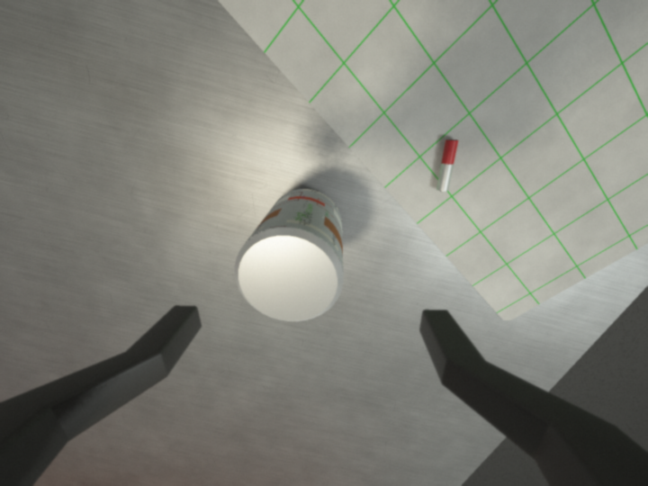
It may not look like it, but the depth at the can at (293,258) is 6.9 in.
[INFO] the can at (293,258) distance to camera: 6.9 in
